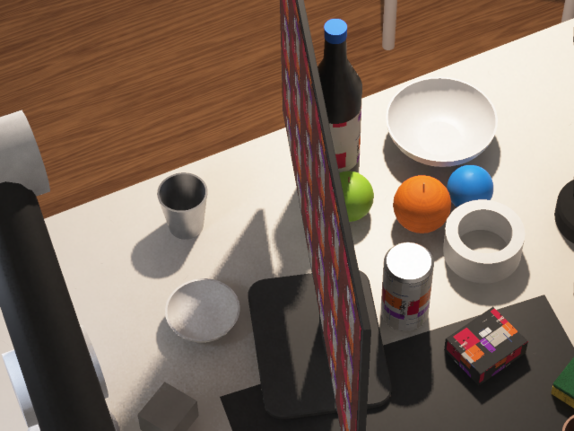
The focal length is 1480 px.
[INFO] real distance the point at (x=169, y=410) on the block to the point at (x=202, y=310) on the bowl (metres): 0.18
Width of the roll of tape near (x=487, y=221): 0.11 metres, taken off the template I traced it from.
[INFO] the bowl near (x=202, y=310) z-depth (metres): 2.09
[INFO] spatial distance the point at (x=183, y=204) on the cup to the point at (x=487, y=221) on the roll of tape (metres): 0.45
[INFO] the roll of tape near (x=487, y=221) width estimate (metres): 0.11
